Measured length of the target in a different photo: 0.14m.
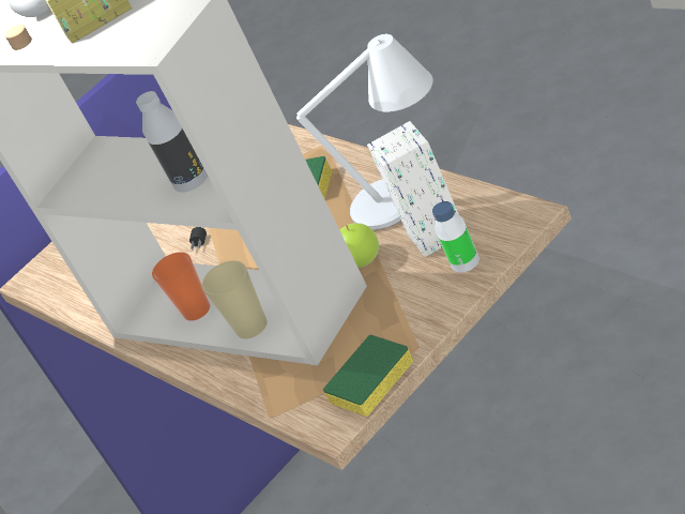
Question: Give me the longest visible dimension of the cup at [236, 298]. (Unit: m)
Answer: 0.12m

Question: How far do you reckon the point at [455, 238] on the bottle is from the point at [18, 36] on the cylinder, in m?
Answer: 0.68m

